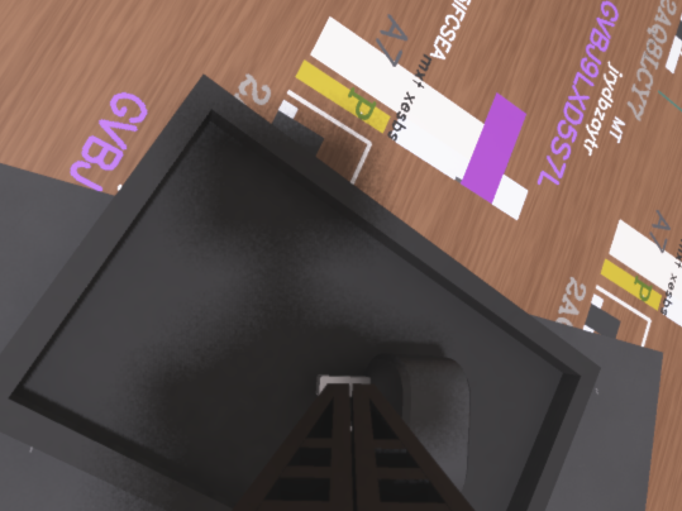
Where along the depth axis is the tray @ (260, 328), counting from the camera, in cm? 19.1
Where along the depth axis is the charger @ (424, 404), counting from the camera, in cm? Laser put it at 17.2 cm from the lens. 17.2
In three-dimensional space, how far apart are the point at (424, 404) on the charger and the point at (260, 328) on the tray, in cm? 5.6
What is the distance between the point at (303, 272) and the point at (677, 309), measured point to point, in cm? 18.3
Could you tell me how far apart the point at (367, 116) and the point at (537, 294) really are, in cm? 9.9
